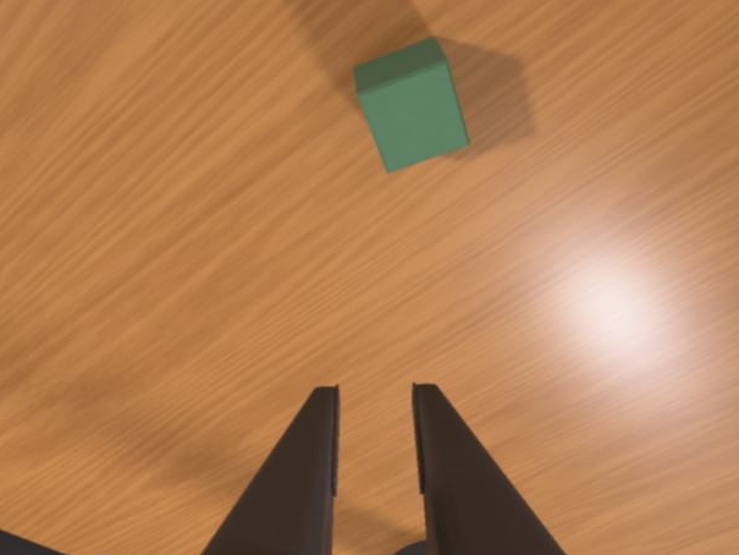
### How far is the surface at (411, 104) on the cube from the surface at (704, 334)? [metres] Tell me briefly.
About 0.26 m, straight-line.

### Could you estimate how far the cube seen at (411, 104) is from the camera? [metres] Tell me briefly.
I'd say 0.208 m.

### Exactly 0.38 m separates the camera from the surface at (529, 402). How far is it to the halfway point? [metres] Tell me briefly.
Going by the figure you gave, it's 0.19 m.

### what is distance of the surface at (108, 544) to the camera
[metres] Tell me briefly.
0.457 m.

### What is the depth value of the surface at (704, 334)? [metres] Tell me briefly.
It's 0.349 m away.

